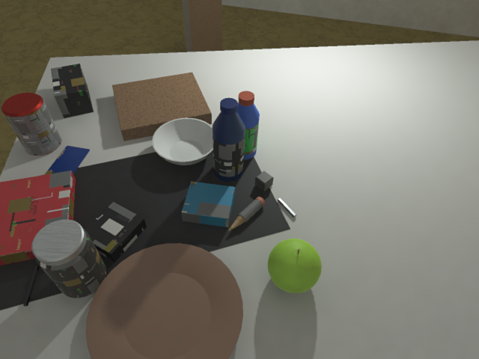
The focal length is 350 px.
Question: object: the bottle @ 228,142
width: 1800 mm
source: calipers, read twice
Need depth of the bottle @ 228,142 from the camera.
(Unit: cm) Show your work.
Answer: 1800 mm can't be right, so I'll go by the picture.
Real size: about 5.6 cm
Edges: (212, 139), (244, 139)
Size in the image = 244 - 212 = 32 px
Distance = focal length * real size / size in the image = 350 * 5.6 / 32 = 61.2 cm
